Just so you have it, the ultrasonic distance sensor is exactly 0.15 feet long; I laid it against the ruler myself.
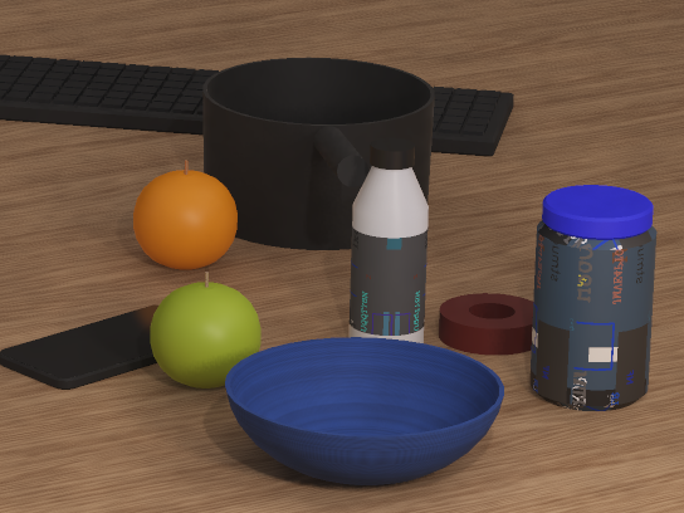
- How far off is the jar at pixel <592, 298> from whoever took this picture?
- 9.4 feet.
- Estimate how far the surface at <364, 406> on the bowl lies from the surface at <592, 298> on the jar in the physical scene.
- 0.5 feet.
